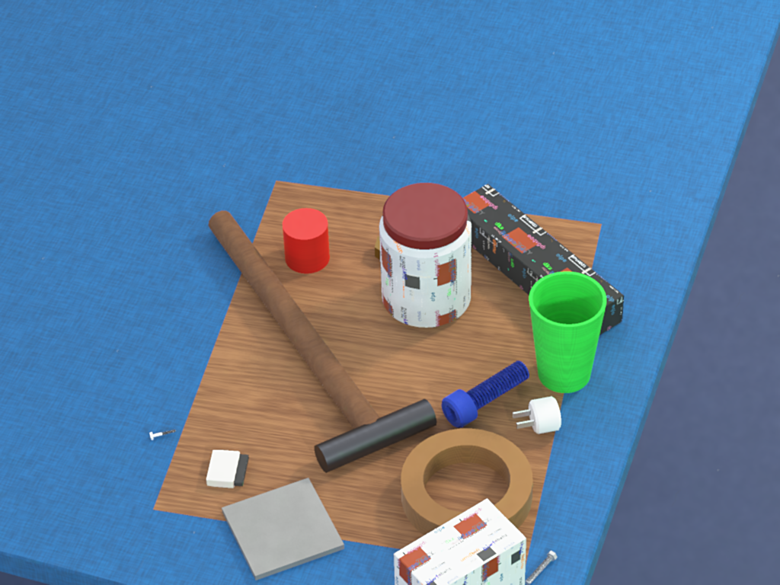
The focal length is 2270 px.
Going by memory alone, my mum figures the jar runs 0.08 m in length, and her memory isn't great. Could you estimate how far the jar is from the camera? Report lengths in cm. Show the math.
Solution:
Actual span ≈ 13.5 cm
Endpoints: (425, 183), (425, 327)
Span in the image = 327 − 183 = 144 px
Depth = focal length × actual span / span in the image = 2270 × 13.5 / 144 = 212.8 cm
